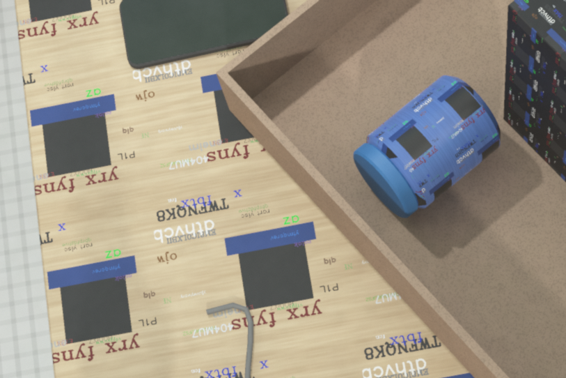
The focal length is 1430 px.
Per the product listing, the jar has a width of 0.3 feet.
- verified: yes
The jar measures 0.3 feet across.
